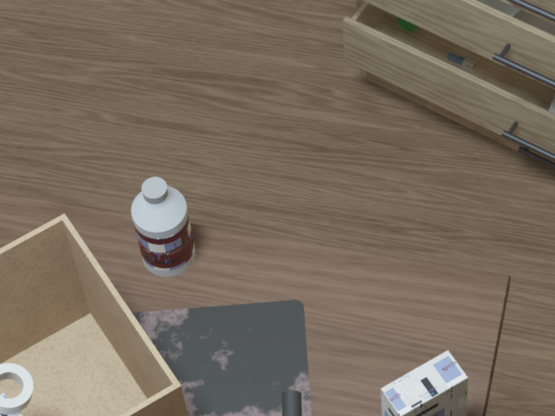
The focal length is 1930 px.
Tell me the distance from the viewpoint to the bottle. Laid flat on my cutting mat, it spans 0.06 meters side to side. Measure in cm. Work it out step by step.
Actual size = 6.0 cm, as given
Edge pixels: (136, 232), (189, 220)
Size in the image = √((189 − 136)² + (232 − 220)²) = 54 px
Distance from the camera = focal length × actual size / size in the image = 1930 × 6.0 / 54 = 214.4 cm
